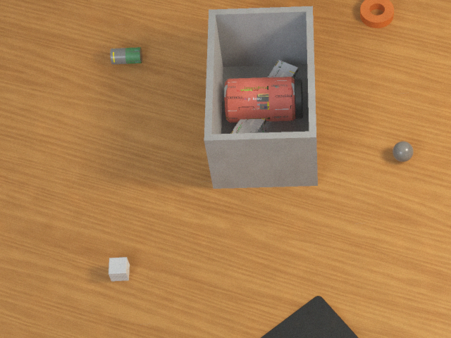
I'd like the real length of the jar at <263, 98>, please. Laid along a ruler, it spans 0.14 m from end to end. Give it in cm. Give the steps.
Real size ≈ 14.0 cm (your figure)
Answer: 14.0 cm
